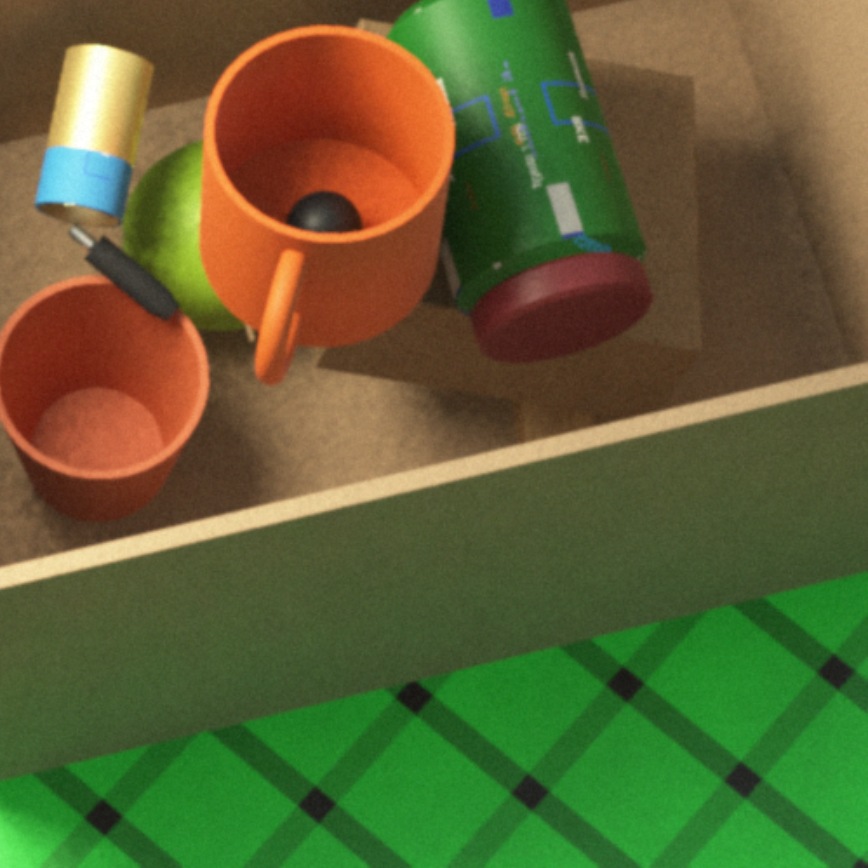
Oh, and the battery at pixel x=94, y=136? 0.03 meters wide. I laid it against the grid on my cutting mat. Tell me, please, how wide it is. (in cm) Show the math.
Actual size ≈ 3.0 cm, as given
So the width is 3.0 cm.
